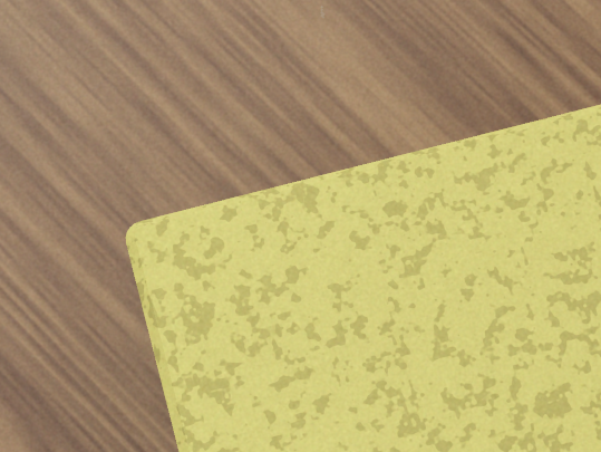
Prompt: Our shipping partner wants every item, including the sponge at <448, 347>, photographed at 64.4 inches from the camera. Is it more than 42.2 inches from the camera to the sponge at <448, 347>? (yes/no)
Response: no

